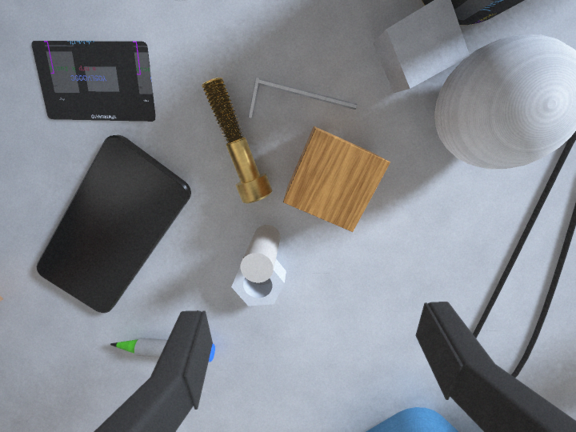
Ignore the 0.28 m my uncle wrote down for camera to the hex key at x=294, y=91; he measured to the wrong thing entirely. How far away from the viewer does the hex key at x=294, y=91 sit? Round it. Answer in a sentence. In camera coordinates, the hex key at x=294, y=91 has a depth of 0.21 m.
